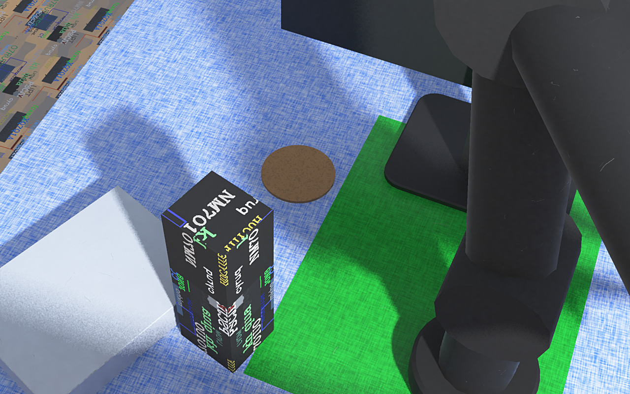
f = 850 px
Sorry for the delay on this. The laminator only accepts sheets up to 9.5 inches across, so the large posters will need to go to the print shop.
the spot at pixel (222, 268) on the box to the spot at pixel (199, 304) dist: 3.8 inches.
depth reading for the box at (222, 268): 27.6 inches.
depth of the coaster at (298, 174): 39.6 inches.
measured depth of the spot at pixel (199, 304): 30.8 inches.
